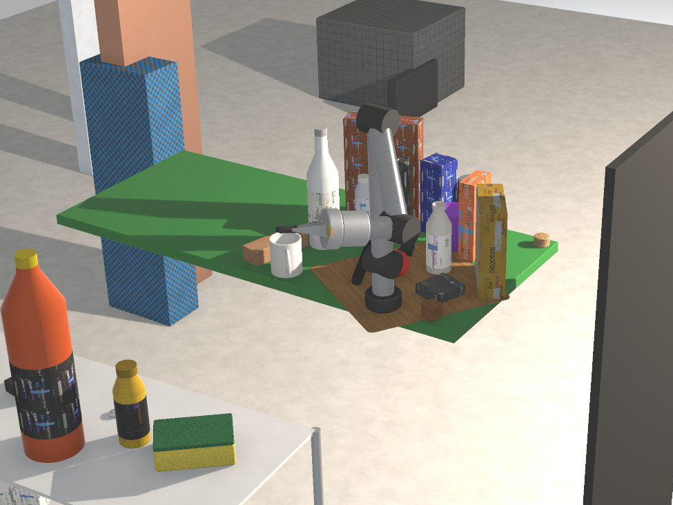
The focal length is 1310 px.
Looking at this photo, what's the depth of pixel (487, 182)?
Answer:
approximately 3.06 meters
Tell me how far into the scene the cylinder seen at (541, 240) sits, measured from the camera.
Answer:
approximately 3.14 meters
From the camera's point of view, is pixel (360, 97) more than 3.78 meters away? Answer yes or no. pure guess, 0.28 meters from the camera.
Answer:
yes
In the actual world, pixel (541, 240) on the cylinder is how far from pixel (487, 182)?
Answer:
approximately 0.21 meters
